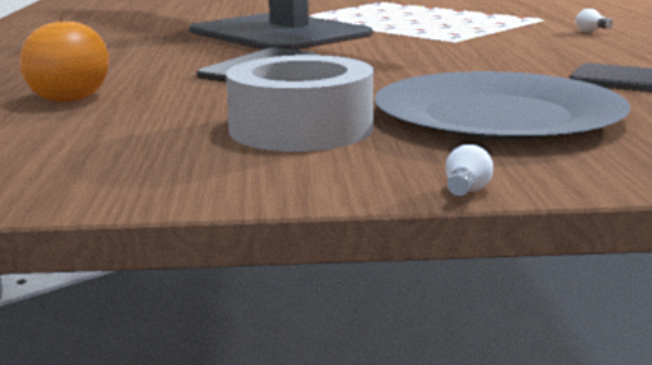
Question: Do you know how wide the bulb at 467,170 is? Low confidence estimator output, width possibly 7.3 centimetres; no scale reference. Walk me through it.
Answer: Depth ≈ 47.8 cm
Endpoints: (446, 170), (492, 170)
Size in the image = 492 - 446 = 46 px
Focal length ≈ 790 px
Physical size = depth · size in the image / focal length = 47.8 · 46 / 790 = 2.8 cm
